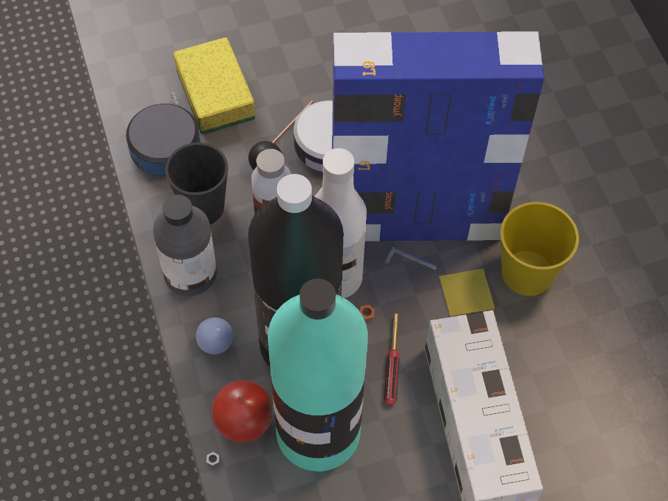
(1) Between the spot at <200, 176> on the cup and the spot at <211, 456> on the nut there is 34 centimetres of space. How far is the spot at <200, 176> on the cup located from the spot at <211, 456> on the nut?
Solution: 34 centimetres
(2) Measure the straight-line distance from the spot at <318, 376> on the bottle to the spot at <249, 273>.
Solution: about 35 centimetres
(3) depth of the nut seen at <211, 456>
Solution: about 126.7 centimetres
